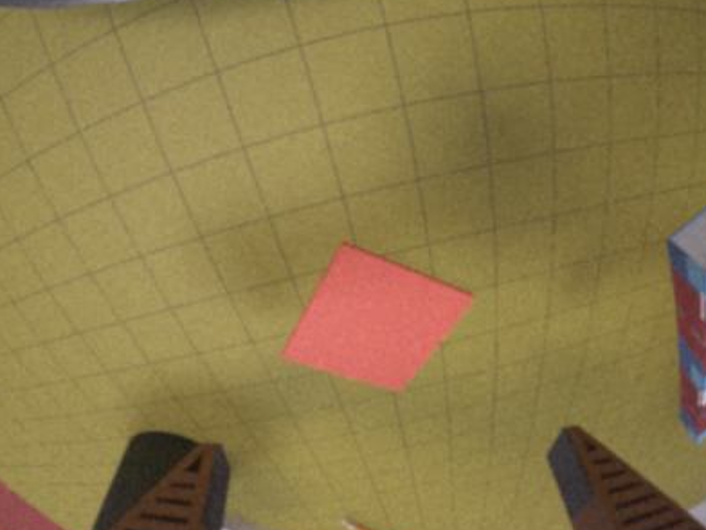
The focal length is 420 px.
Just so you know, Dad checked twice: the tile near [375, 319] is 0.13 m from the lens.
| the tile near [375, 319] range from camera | 0.13 m |
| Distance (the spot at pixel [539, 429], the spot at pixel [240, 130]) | 0.184 m |
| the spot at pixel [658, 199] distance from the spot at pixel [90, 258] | 0.186 m |
